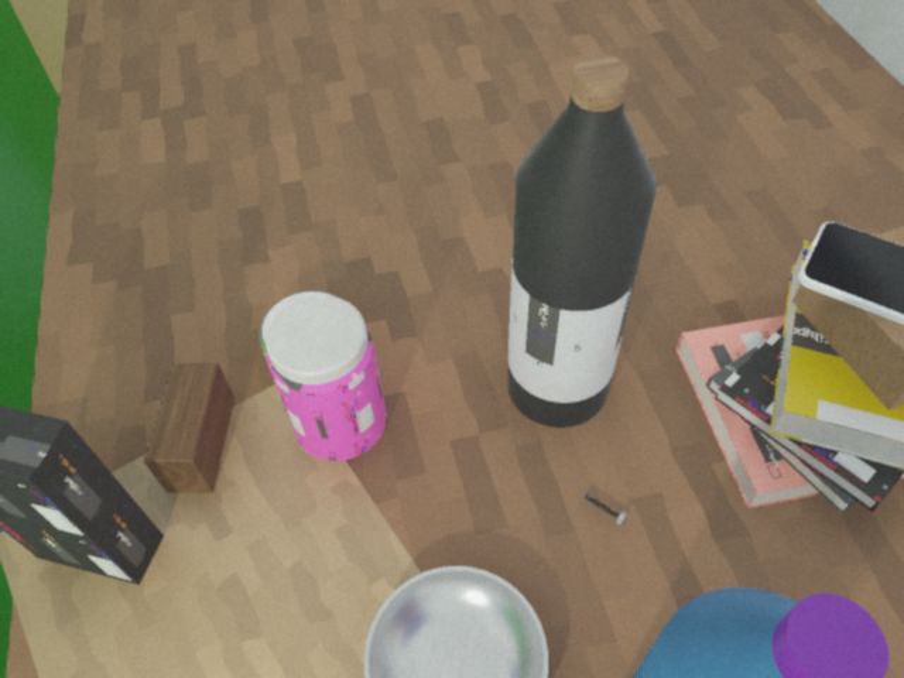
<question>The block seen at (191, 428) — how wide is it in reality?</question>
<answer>5.9cm.</answer>
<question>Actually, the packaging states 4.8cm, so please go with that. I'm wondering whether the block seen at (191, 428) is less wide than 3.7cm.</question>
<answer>No.</answer>
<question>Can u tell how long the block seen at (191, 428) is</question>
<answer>8.6cm.</answer>
